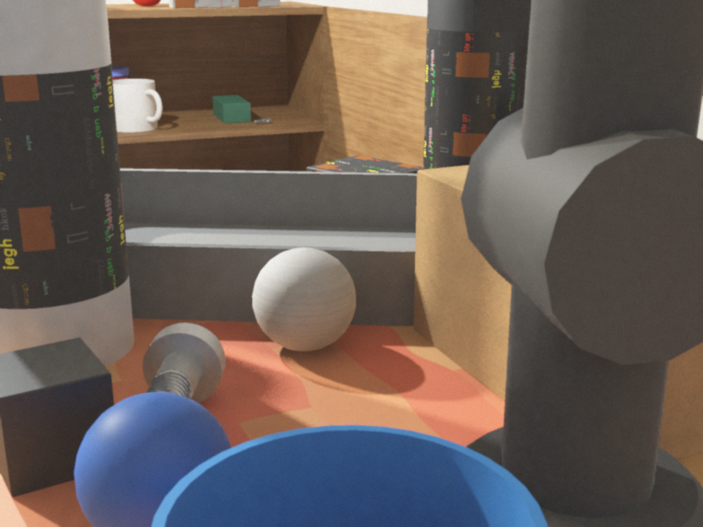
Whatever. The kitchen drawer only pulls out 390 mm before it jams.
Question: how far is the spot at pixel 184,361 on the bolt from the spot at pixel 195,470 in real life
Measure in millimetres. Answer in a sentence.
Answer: The spot at pixel 184,361 on the bolt and the spot at pixel 195,470 are 193 mm apart.

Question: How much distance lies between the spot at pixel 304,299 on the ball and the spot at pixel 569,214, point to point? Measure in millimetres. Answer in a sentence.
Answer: The vector from the spot at pixel 304,299 on the ball to the spot at pixel 569,214 has a length of 243 mm.

